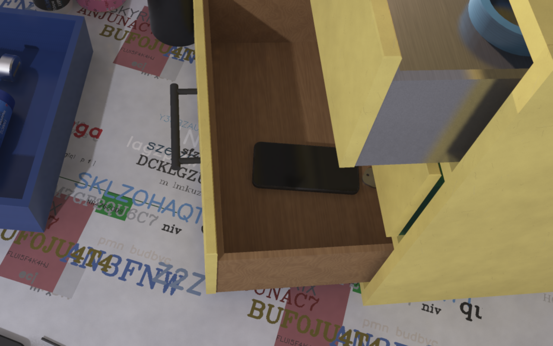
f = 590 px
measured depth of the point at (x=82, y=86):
85.6 cm
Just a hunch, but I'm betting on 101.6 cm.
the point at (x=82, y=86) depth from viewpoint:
85.6 cm
